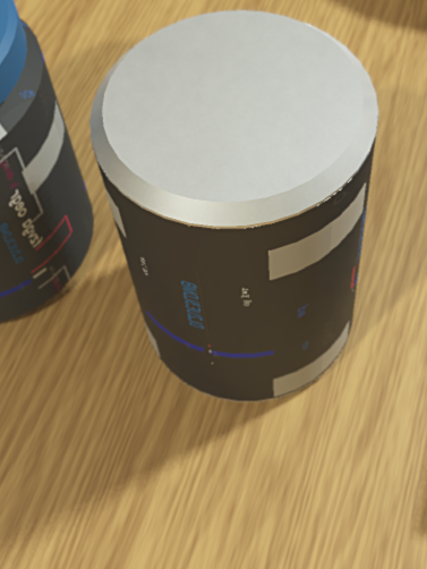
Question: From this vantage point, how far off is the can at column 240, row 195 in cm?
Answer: About 18.9 centimetres

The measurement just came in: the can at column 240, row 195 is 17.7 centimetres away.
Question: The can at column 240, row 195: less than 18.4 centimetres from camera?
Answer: Yes

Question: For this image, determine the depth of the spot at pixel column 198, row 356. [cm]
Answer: About 23.9 centimetres

